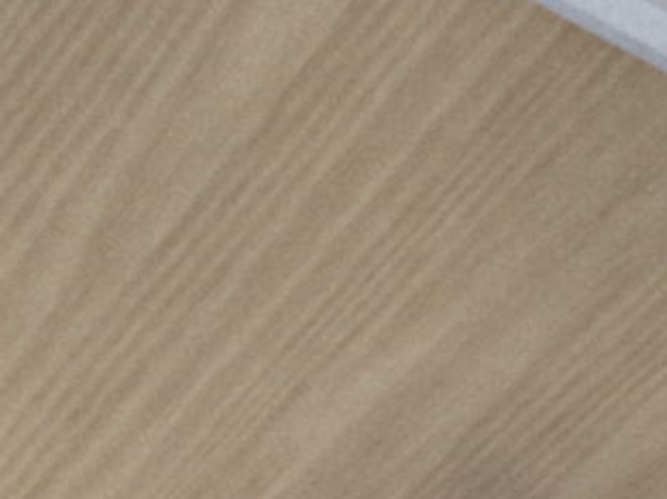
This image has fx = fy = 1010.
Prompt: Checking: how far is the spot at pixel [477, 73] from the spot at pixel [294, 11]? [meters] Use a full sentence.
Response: The distance from the spot at pixel [477, 73] to the spot at pixel [294, 11] is 0.029m.

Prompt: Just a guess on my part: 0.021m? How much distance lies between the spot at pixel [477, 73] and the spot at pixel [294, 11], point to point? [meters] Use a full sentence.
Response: From the spot at pixel [477, 73] to the spot at pixel [294, 11] it is 0.029m.

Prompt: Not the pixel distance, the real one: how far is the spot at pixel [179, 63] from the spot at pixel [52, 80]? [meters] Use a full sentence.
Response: The 3D distance between the spot at pixel [179, 63] and the spot at pixel [52, 80] comes to 0.021m.

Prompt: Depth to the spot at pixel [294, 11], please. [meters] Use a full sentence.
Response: The range from the camera to the spot at pixel [294, 11] is 0.154m.

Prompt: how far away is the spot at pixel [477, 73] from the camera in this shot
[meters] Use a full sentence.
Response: The camera is separated from the spot at pixel [477, 73] by 0.152m.

